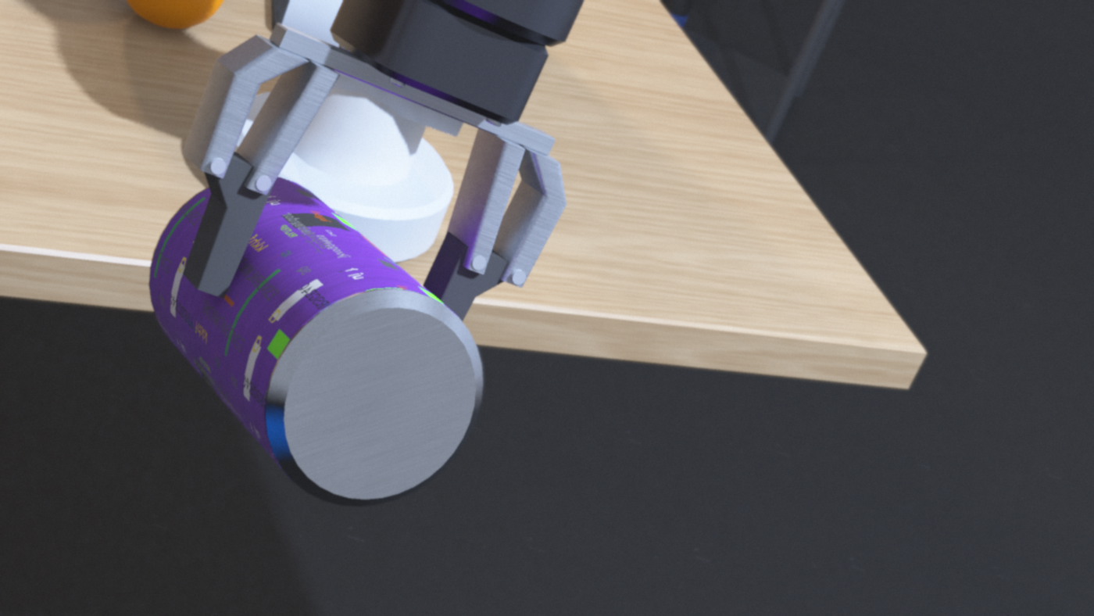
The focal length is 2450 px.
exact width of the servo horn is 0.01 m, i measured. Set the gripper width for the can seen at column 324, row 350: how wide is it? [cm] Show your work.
Distance from the camera ≈ 70.8 cm
Edges: (230, 408), (397, 264)
Size in pixels = √((397 − 230)² + (408 − 264)²) = 221 px
Actual size = distance from the camera × size in pixels / focal length = 70.8 × 221 / 2450 = 6.4 cm
